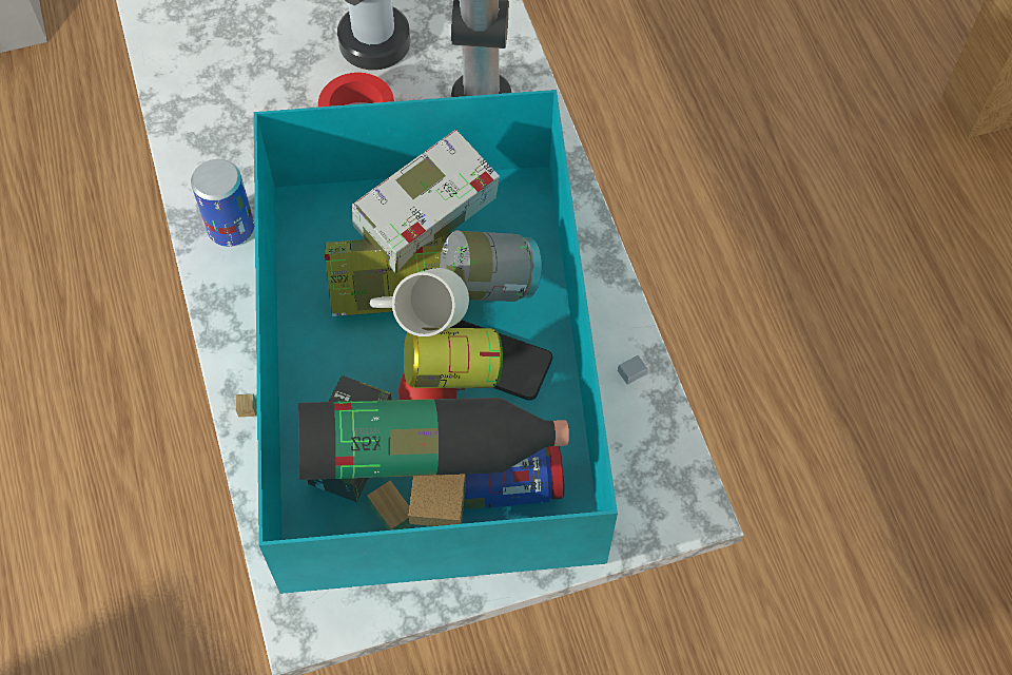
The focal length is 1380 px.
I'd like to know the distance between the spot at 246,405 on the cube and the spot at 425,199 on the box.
I get 0.35m.
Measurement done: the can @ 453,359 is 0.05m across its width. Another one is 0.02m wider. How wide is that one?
That comes to 0.07m.
